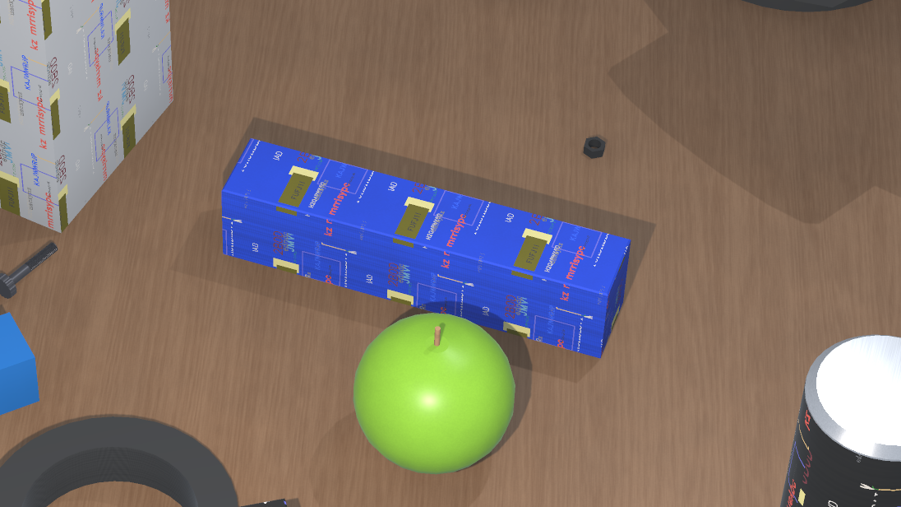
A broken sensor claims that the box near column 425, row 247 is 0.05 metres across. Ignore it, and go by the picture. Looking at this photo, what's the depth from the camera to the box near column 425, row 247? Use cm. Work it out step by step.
True size ≈ 5.6 cm
Edges: (406, 303), (437, 188)
Apparent size = √((437 - 406)² + (303 - 188)²) = 119 px
Focal length ≈ 2880 px
Depth = focal length × true size / apparent size = 2880 × 5.6 / 119 = 135.5 cm
